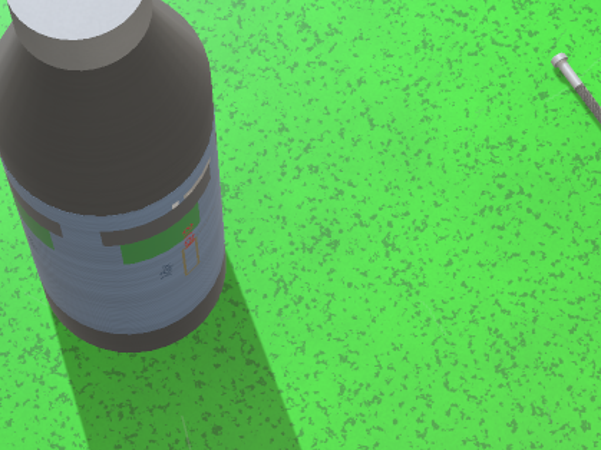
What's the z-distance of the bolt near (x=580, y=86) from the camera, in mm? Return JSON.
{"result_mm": 545}
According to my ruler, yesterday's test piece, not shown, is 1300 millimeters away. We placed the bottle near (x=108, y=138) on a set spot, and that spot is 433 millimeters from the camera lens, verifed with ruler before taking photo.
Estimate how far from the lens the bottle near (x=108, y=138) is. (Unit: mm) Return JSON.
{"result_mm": 433}
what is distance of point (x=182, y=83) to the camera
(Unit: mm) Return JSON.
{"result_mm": 441}
